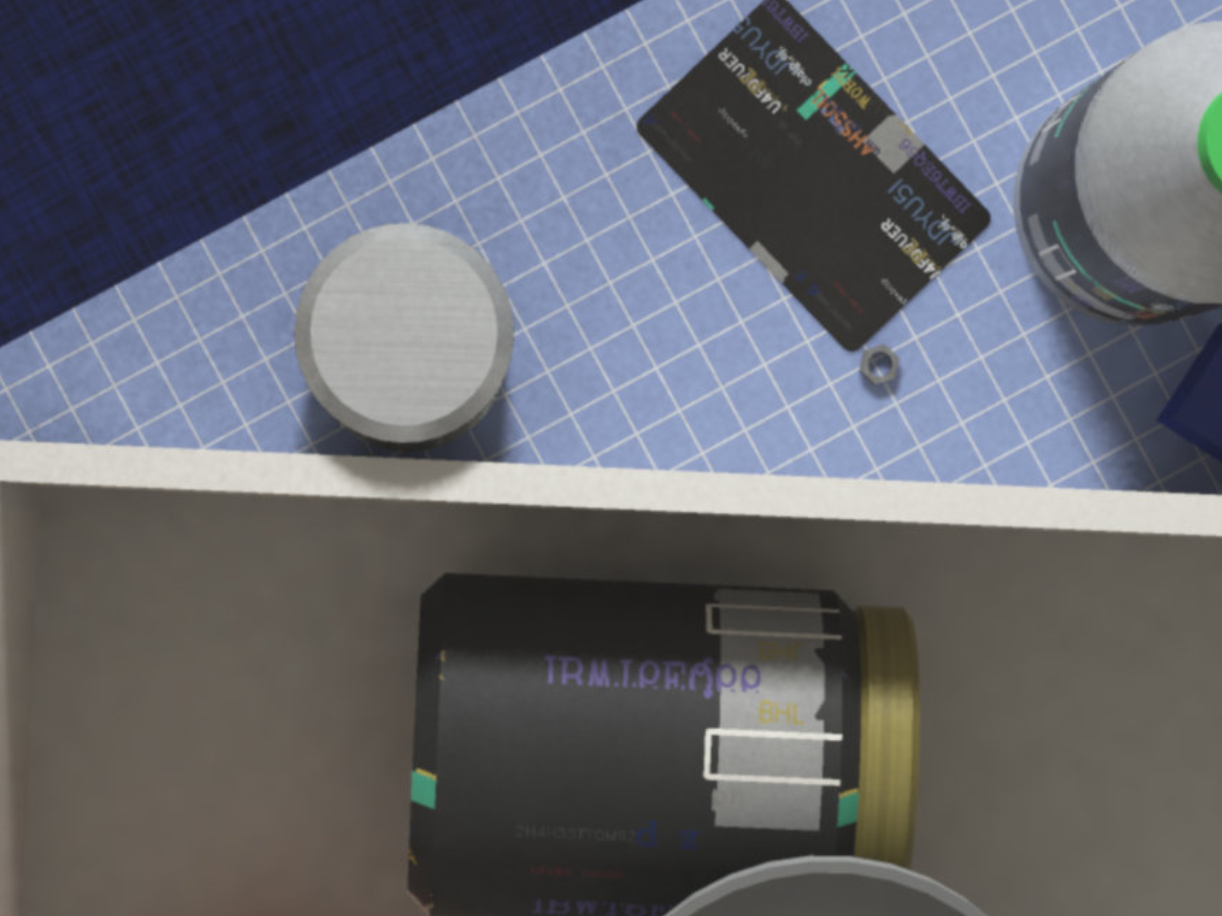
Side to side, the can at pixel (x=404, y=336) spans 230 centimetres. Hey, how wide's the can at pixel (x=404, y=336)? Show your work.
230 centimetres can't be right, so I'll go by the picture.
Distance ≈ 110.2 cm
Edges: (326, 255), (484, 413)
Apparent size = √((484 − 326)² + (413 − 255)²) = 223 px
Focal length ≈ 4580 px
Real size = distance × apparent size ÷ focal length = 110.2 × 223 ÷ 4580 = 5.4 cm
